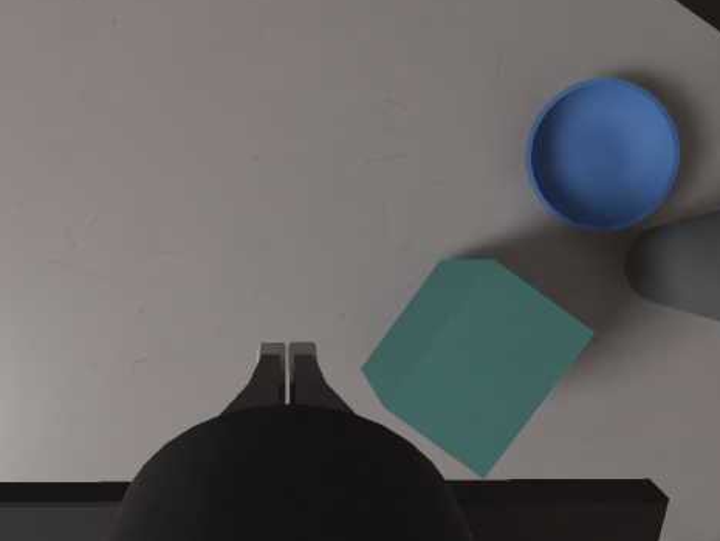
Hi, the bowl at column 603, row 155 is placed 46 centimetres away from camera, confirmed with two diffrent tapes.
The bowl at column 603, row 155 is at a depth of 46 centimetres.
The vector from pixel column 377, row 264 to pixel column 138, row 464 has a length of 26 centimetres.
